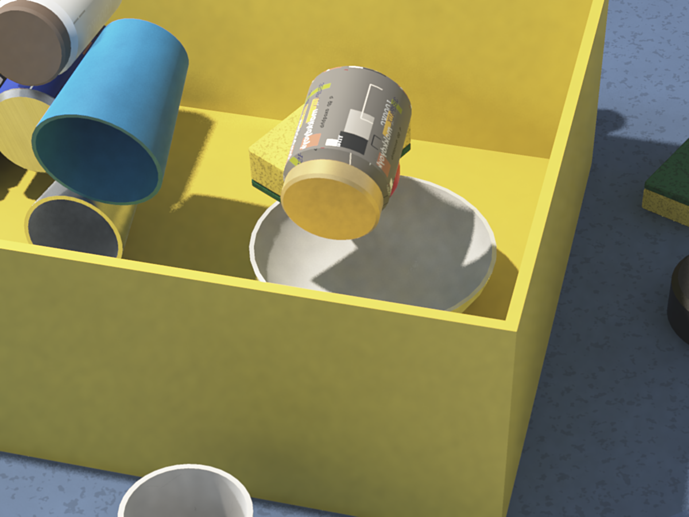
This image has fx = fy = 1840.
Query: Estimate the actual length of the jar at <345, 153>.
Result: 110 millimetres
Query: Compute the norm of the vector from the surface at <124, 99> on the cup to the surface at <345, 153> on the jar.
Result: 169 millimetres
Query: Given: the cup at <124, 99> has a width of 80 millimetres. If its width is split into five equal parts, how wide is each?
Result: 16 millimetres
